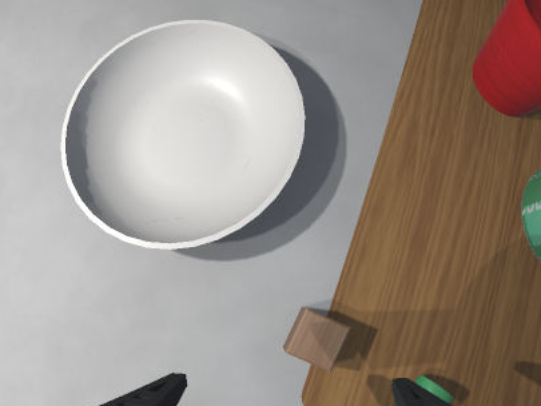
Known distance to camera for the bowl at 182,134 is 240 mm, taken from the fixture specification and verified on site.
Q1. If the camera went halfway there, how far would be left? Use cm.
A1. 12

